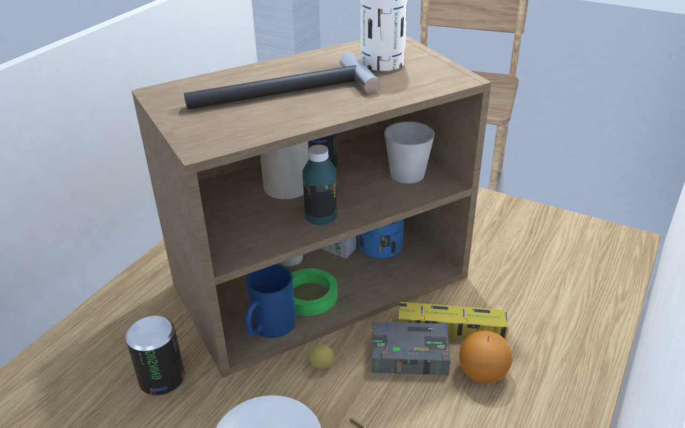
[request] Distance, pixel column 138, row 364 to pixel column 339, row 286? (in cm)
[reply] About 39.1 cm.
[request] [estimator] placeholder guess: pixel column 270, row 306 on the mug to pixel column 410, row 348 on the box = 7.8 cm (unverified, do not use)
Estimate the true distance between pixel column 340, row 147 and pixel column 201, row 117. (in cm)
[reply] About 37.5 cm.
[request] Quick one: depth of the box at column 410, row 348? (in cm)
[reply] About 107.8 cm.
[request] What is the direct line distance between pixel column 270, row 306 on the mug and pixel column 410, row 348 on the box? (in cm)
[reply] About 24 cm.
